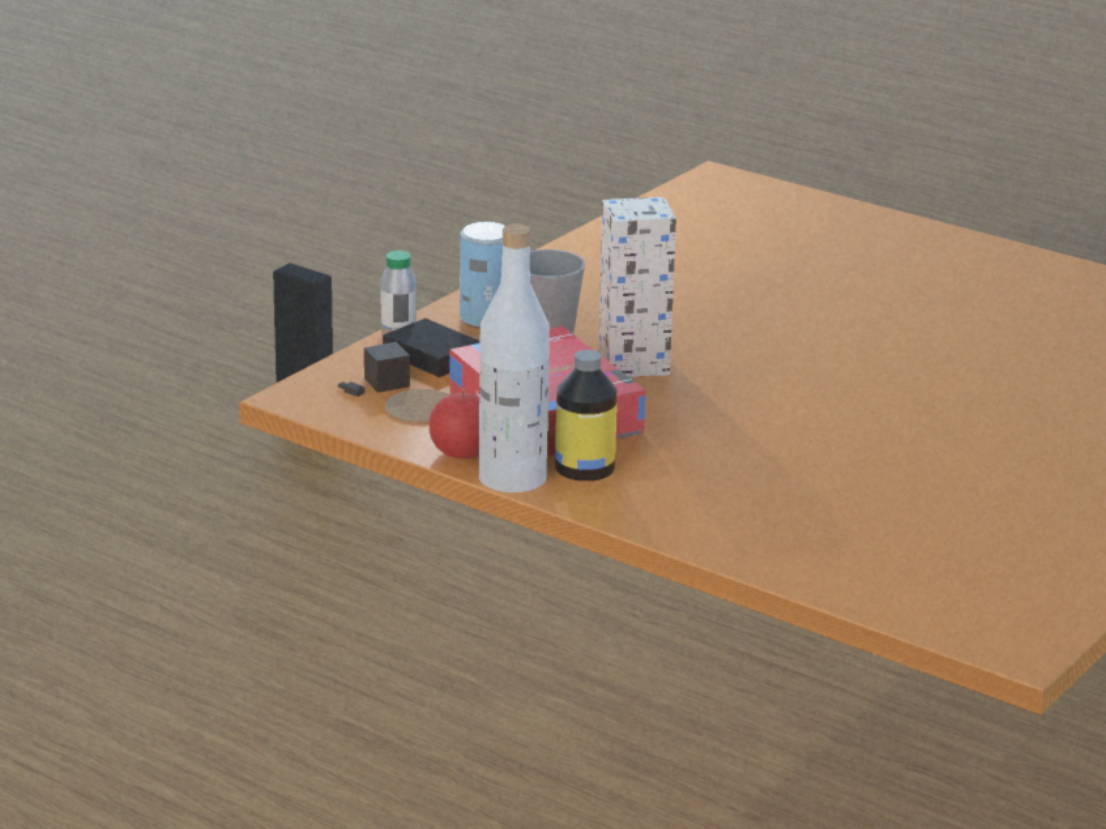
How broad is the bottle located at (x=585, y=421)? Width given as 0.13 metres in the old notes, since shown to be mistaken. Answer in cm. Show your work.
Distance from the camera: about 298.3 cm
Edges: (557, 415), (616, 416)
Apparent size = sqrt((616 - 557)^2 + (416 - 415)^2) = 59 px
Focal length: about 2670 px
True size = distance from the camera * apparent size / focal length = 298.3 * 59 / 2670 = 6.6 cm
